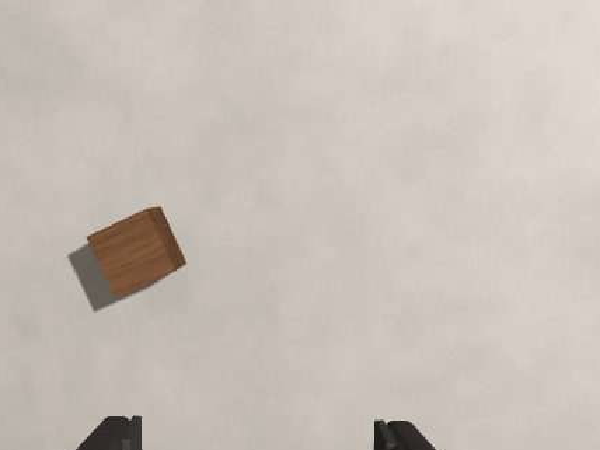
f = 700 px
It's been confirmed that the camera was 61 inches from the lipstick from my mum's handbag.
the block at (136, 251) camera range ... 14 inches.
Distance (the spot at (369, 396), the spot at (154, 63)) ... 9 inches.
